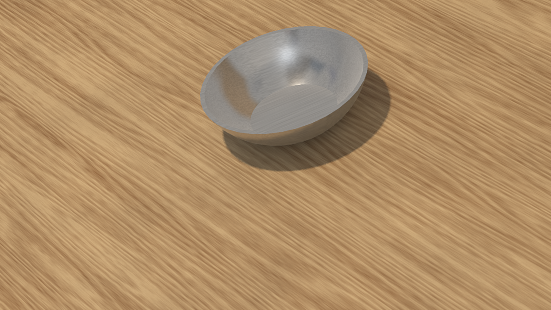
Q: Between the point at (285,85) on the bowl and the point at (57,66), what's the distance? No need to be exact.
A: 20cm
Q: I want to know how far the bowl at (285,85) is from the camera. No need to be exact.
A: 110cm
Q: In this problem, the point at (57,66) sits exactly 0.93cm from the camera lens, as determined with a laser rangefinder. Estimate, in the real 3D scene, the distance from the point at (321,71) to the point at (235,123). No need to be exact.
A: 7cm
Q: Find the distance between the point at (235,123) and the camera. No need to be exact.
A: 107cm
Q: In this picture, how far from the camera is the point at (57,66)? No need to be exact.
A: Roughly 120cm. The 0.93cm figure must have the wrong number or unit.
